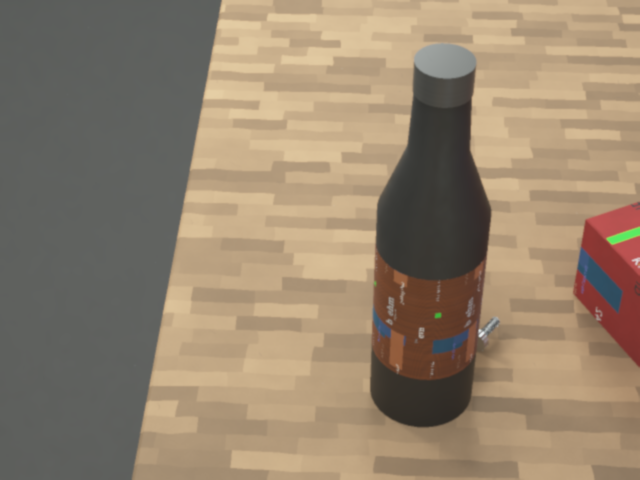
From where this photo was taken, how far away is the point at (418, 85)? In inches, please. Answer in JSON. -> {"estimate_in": 26.1}
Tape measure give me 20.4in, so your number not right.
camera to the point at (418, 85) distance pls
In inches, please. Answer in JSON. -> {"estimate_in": 20.4}
